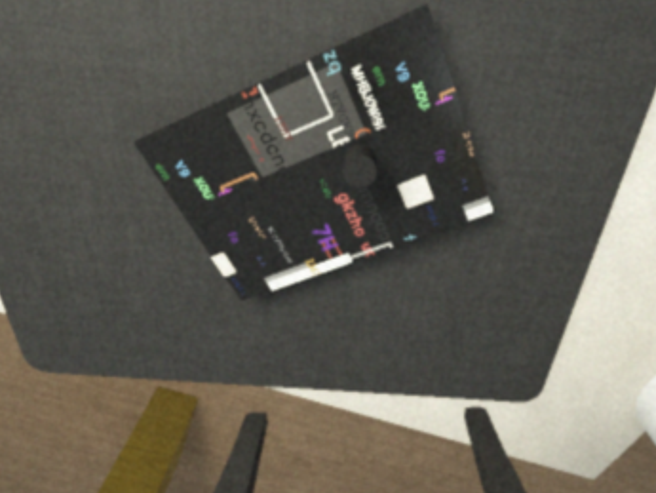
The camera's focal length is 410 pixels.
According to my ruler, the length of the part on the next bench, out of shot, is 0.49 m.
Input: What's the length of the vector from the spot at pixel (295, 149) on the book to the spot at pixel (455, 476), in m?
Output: 1.917 m
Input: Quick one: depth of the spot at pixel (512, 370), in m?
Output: 0.313 m
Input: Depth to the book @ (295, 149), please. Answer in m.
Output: 0.23 m
